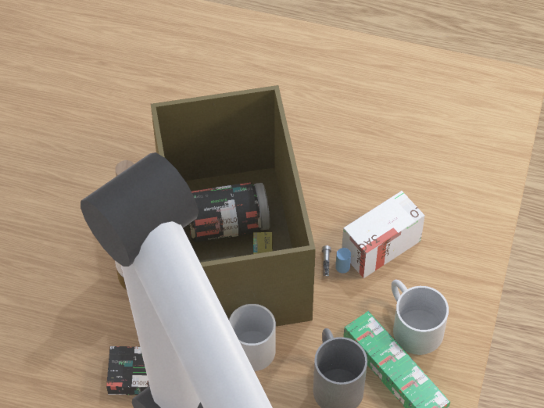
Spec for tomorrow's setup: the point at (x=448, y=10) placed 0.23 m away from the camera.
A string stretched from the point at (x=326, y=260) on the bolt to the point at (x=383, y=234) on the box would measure 0.11 m.
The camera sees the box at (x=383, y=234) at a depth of 2.39 m.
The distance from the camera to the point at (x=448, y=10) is 3.93 m.
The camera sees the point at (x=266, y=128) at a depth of 2.45 m.
